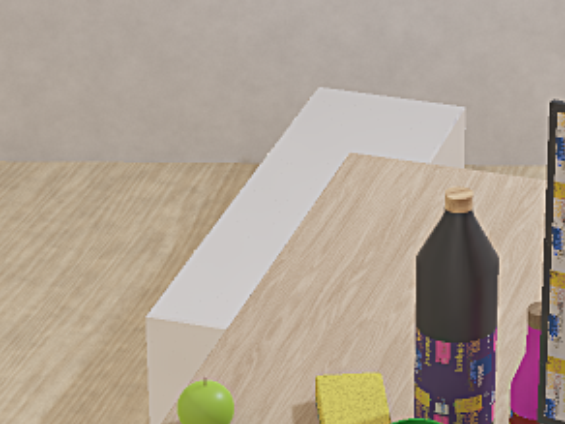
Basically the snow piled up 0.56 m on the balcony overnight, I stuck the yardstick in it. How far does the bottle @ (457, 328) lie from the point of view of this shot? I'd say 2.97 m.
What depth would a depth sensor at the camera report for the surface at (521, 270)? 3.43 m from the camera.
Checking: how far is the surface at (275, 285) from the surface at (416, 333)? The distance is about 0.43 m.
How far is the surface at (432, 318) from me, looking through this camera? It's 2.97 m away.
